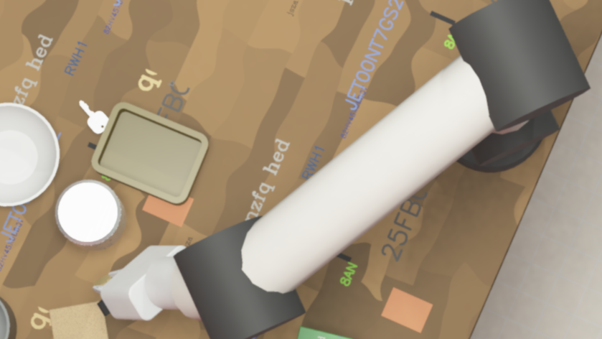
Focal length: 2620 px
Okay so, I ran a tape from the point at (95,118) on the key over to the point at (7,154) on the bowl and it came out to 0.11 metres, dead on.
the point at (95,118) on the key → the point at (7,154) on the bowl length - 0.11 metres
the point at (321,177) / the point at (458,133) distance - 0.16 metres
